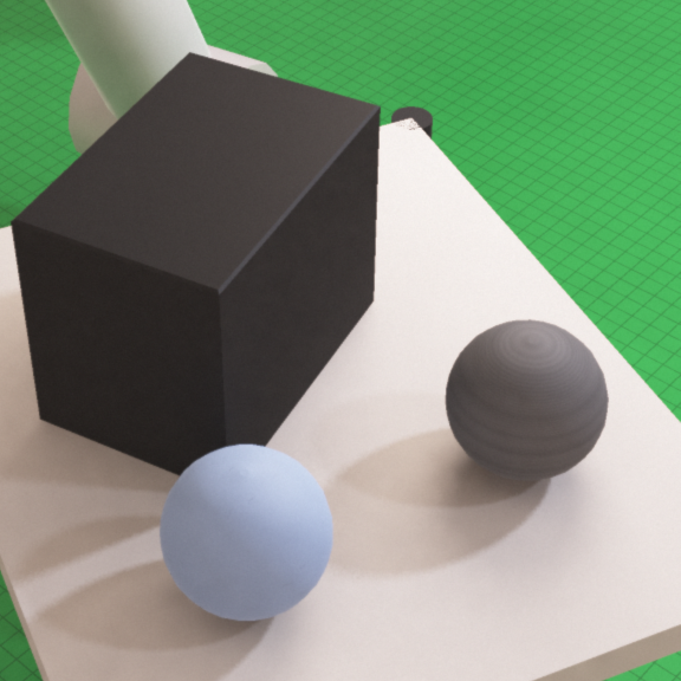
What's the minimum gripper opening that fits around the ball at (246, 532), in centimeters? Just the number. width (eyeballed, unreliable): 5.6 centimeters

4.1

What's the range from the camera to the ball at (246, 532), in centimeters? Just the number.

38.4

